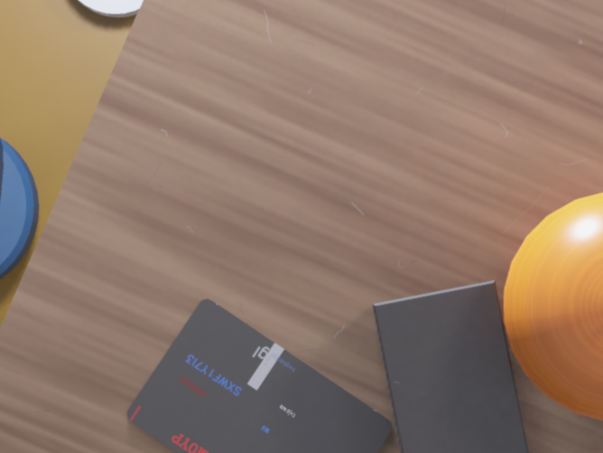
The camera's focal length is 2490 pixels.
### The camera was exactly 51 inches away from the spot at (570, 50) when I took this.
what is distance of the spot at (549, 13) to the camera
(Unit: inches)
51 inches.

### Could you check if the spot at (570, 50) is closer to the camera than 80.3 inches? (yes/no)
Yes

